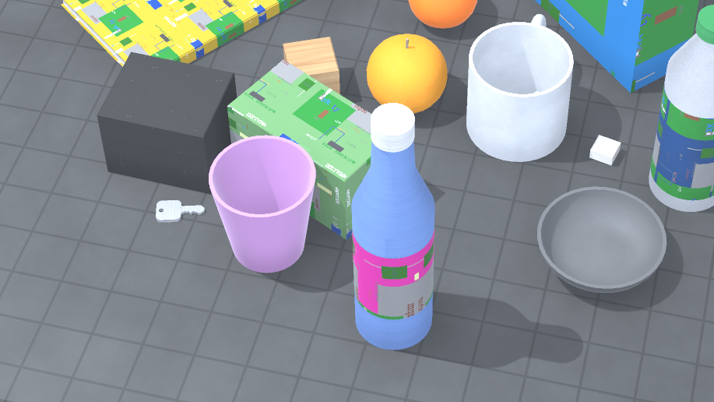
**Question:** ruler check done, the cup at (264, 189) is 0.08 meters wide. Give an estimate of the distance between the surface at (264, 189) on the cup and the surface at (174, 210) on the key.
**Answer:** 0.08 meters

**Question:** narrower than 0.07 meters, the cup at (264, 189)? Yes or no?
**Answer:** No

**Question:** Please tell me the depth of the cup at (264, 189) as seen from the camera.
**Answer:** 1.36 meters

